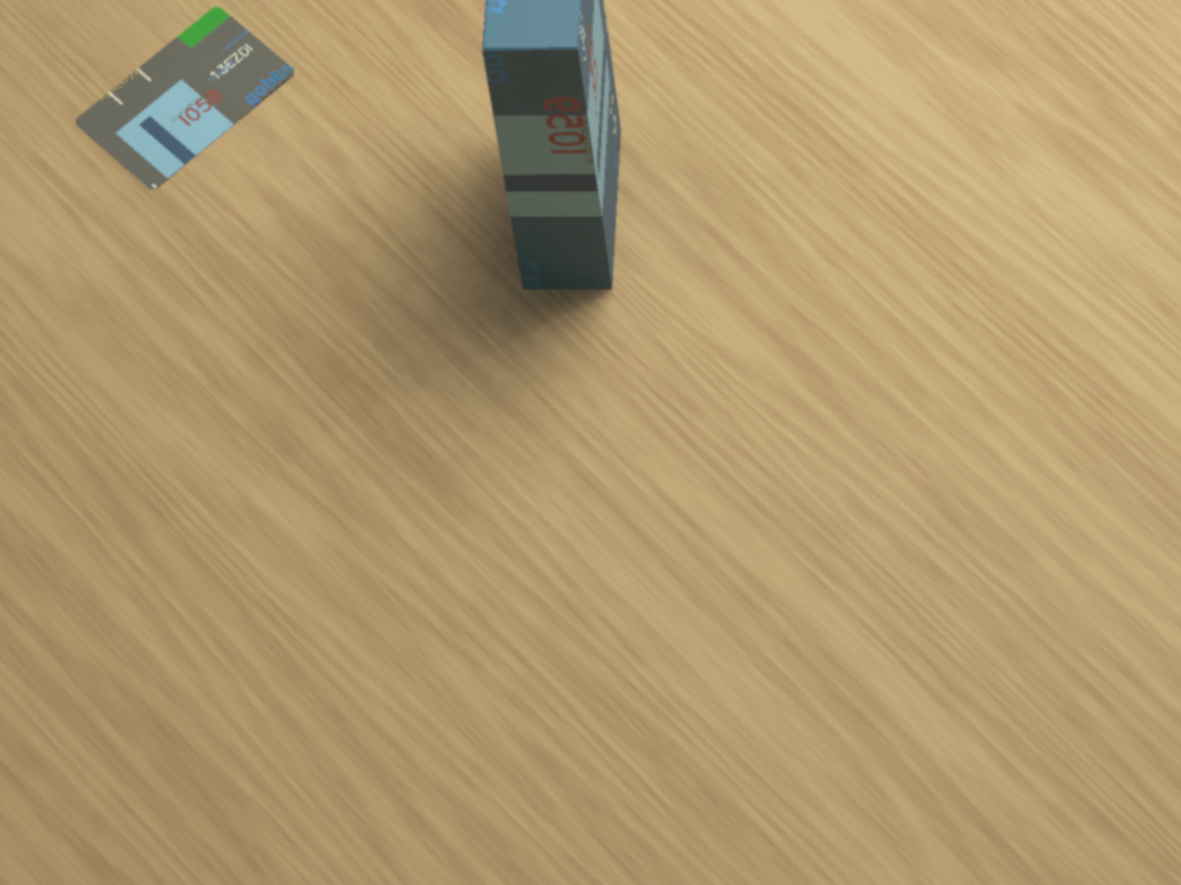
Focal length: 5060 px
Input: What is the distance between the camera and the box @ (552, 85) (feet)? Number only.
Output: 6.6
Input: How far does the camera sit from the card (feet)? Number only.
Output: 7.3
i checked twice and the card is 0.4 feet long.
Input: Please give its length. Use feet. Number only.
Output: 0.4
